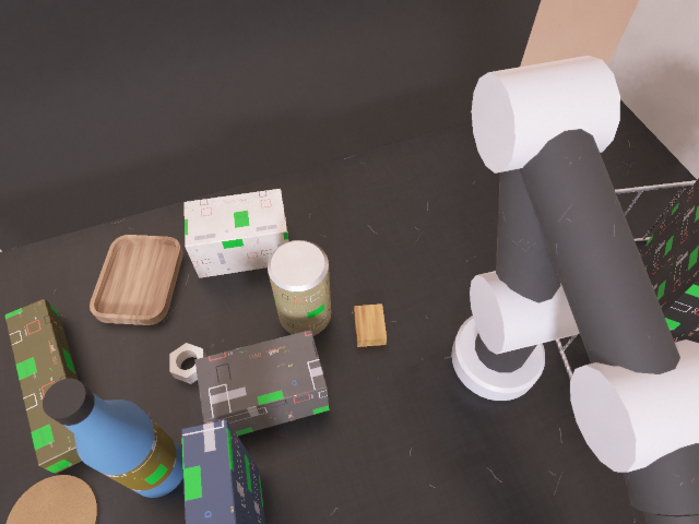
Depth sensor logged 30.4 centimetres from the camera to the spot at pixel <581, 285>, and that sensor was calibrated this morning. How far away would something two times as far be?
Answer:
60.8 centimetres.
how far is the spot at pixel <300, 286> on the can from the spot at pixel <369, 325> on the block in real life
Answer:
Roughly 9.7 centimetres.
